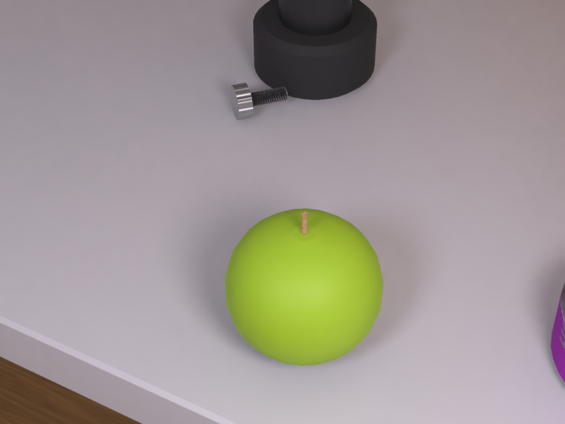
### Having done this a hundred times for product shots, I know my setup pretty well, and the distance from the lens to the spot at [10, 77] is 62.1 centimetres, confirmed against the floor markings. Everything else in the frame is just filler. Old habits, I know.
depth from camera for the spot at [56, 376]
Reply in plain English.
It's 48.6 centimetres away.

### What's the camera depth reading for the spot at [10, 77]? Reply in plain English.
That's 62.1 centimetres.

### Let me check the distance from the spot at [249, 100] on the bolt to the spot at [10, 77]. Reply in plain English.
Straight line: 14.6 centimetres.

